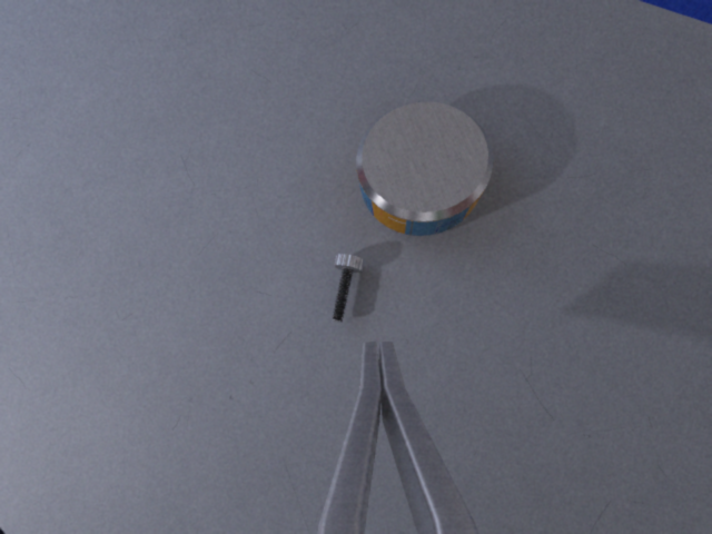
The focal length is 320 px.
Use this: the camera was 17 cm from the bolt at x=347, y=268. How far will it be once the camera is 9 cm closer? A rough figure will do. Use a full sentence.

That comes to 8 cm.

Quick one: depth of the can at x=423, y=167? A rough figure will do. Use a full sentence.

The range from the camera to the can at x=423, y=167 is 16 cm.

